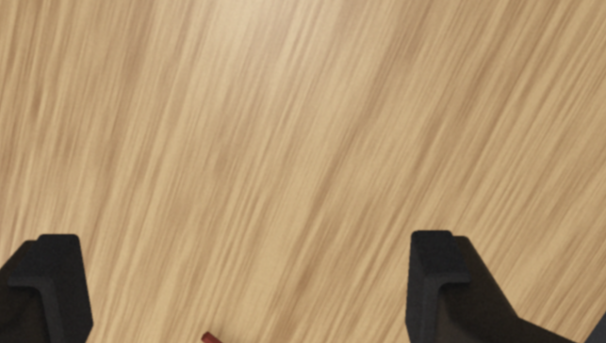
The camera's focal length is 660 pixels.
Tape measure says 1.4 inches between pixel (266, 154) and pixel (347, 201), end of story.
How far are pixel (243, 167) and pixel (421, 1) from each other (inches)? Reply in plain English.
It comes to 3.3 inches.
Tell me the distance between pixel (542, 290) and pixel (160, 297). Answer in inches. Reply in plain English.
6 inches
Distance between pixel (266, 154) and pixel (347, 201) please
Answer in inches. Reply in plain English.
You said it's 1.4 inches.
